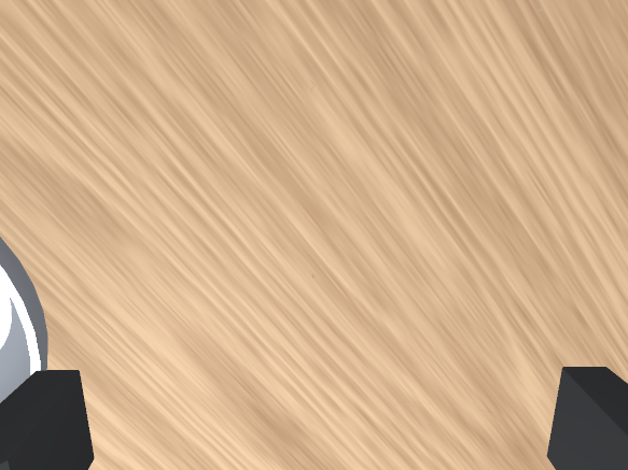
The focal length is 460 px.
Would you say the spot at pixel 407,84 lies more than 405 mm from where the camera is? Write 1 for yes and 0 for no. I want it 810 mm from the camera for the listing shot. 0
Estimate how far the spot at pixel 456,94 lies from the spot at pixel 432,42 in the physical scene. 19 mm
